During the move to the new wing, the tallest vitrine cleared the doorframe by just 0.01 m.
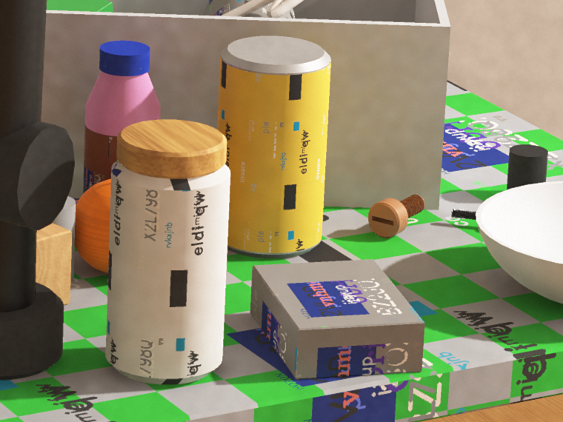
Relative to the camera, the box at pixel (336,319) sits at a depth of 2.01 m.
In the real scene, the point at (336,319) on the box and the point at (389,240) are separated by 0.22 m, point to point.
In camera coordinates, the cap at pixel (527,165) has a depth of 2.29 m.
